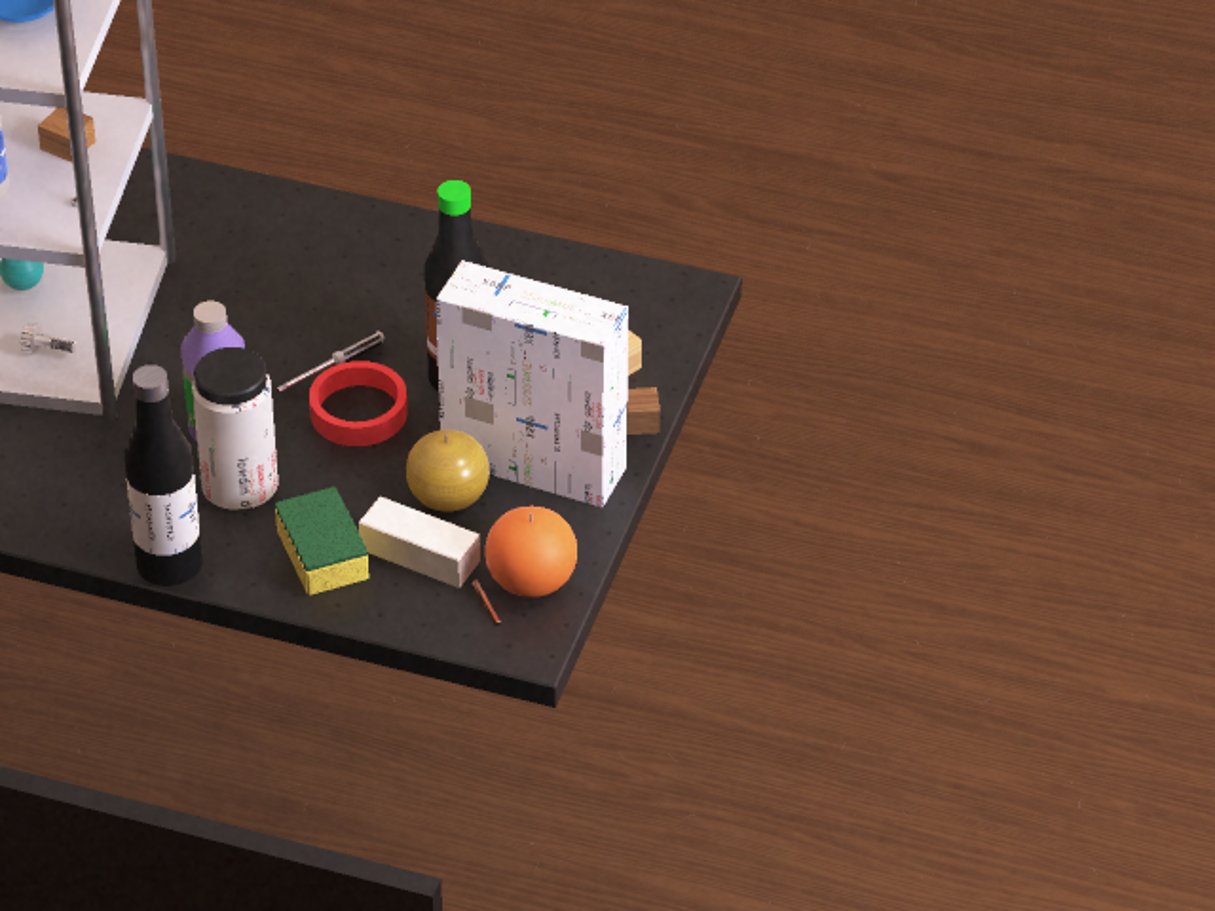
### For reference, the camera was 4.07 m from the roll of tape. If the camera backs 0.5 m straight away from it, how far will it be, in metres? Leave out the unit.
4.57

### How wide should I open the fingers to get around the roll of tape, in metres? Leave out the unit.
0.1

